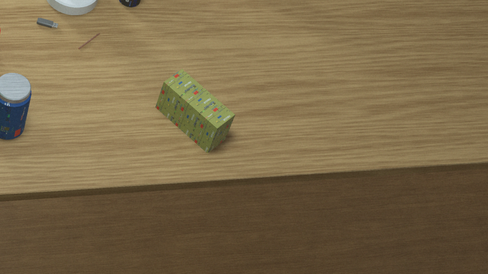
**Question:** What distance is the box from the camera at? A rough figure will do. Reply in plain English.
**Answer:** Measured from the camera, the box is 280 centimeters away.

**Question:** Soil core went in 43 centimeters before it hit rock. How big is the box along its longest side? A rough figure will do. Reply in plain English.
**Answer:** The true length of the box, not its pixel size, is 18 centimeters.

